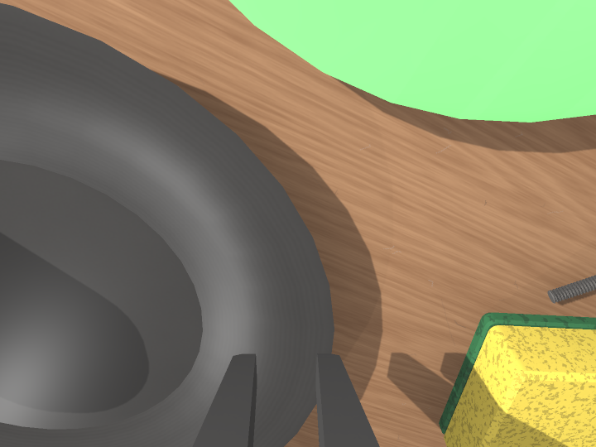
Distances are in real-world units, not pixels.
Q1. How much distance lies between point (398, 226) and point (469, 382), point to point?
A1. 75 mm

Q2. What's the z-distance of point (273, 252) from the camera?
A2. 140 mm

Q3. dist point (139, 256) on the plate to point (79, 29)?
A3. 69 mm

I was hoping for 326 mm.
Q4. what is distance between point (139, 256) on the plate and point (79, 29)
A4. 69 mm

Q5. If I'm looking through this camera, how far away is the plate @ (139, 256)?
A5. 152 mm

